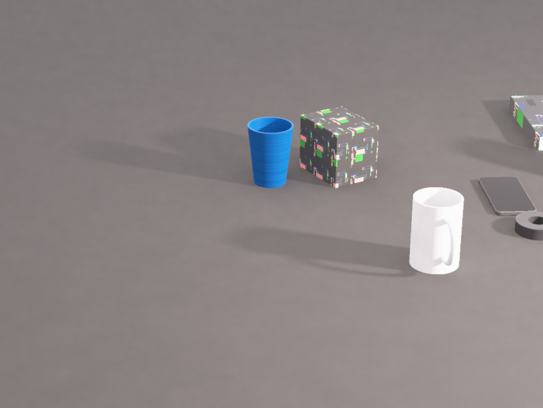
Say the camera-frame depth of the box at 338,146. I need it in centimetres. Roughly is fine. 236 cm
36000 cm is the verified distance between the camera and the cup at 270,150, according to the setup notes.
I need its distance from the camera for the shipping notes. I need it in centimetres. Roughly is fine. I think there's been a mix-up: it looks like 235 cm, not 36000 cm.
